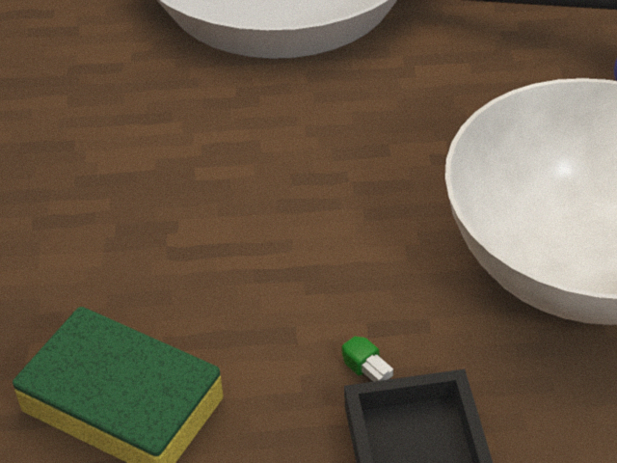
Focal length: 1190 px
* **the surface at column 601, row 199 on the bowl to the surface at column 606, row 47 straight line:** 18 cm
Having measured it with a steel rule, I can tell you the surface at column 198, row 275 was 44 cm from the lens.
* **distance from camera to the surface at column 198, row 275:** 44 cm
